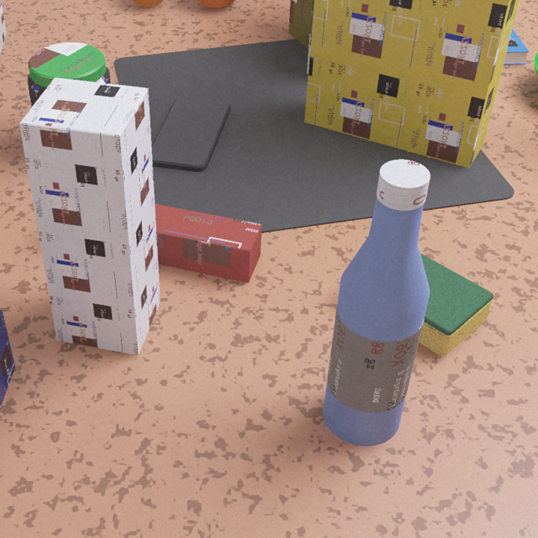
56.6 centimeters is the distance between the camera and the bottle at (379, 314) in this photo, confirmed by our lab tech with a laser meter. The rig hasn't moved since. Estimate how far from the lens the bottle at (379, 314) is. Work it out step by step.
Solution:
Depth ≈ 56.6 cm (from the question)
So the depth is 56.6 cm.
